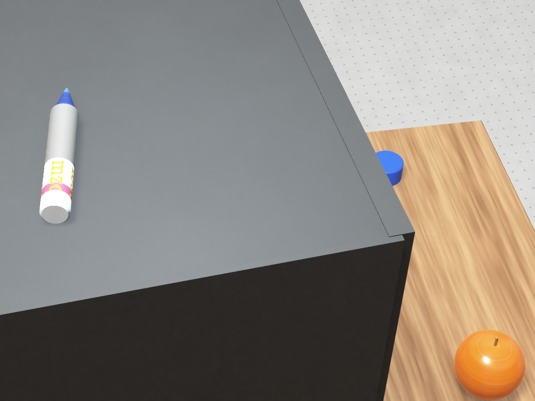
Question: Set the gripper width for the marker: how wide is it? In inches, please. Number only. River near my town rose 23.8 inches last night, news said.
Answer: 0.5

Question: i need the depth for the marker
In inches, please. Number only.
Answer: 21.5

